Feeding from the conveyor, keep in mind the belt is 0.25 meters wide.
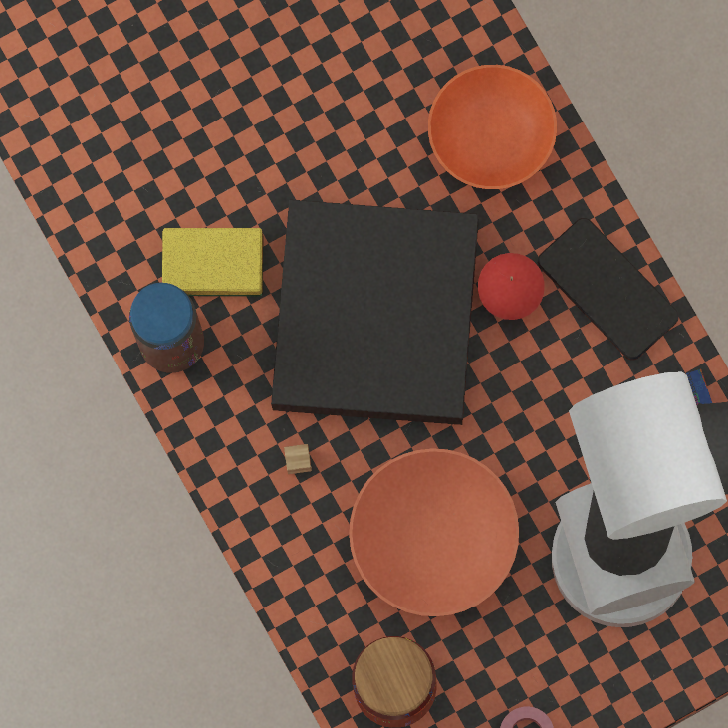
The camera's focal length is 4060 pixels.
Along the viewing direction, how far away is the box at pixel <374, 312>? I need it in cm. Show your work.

Real size: about 19.4 cm
Edge pixels: (279, 304), (470, 319)
Size in pixels = sqrt((470 - 279)^2 + (319 - 304)^2) = 192 px
Distance from the camera = focal length * real size / size in pixels = 4060 * 19.4 / 192 = 410.2 cm
